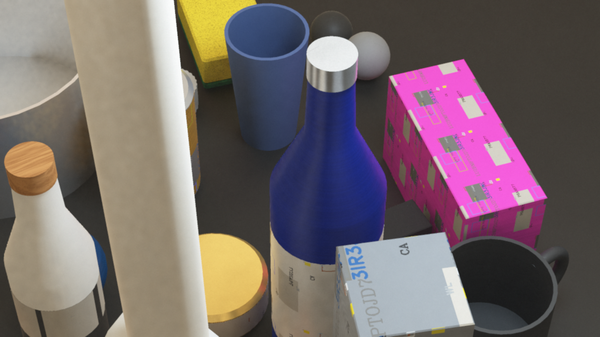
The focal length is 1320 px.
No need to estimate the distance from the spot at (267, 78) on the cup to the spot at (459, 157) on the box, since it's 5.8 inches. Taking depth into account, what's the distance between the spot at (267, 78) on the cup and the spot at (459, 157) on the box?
The vector from the spot at (267, 78) on the cup to the spot at (459, 157) on the box has a length of 5.8 inches.

